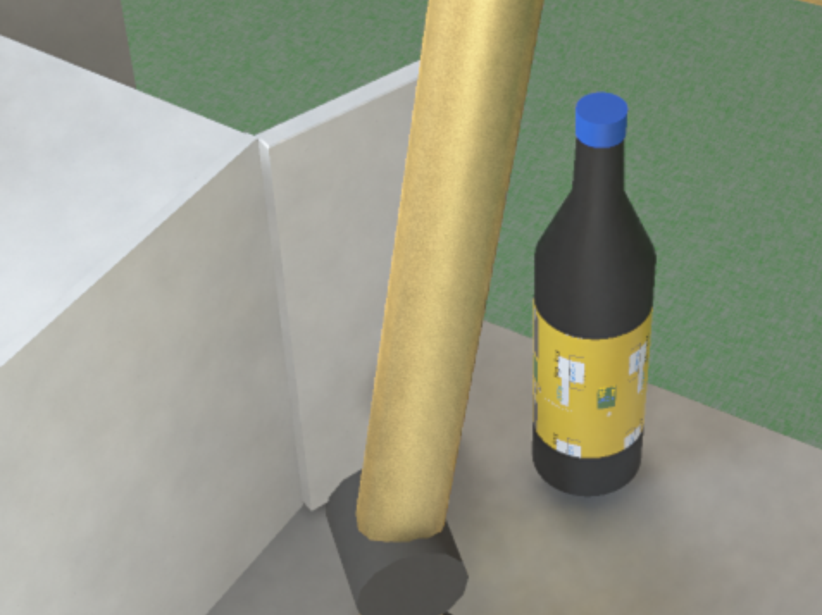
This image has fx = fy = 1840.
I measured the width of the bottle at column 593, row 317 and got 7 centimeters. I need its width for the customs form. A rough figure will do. 7 centimeters
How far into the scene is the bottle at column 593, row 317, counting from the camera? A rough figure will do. approximately 108 centimeters
